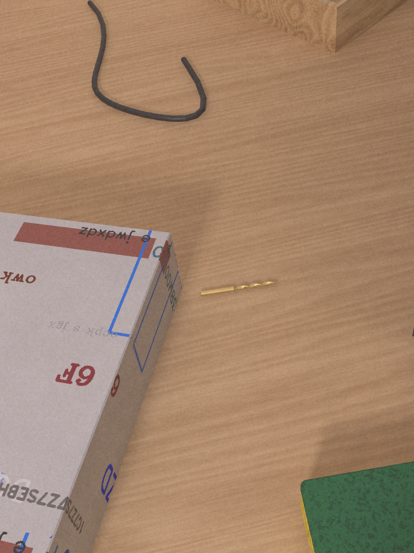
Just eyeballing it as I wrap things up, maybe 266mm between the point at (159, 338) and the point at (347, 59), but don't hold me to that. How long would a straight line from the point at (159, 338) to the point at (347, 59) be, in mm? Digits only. 317
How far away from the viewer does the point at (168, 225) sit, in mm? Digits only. 505
